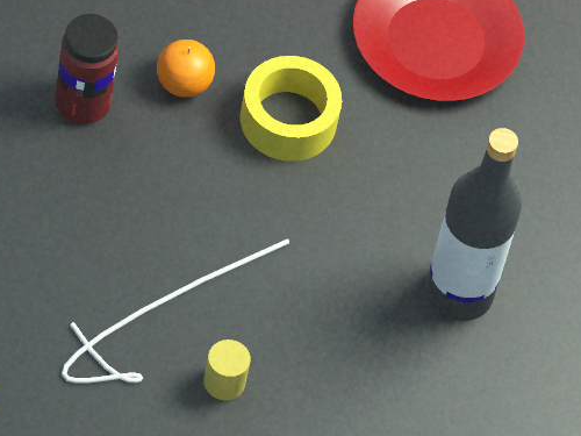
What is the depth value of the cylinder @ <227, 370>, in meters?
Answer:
Depth: 4.21m.
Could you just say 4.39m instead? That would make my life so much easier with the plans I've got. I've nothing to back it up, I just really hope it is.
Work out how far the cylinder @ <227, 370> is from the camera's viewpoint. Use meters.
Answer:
Roughly 4.21m.
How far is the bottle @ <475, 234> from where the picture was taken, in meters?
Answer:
About 4.19m.
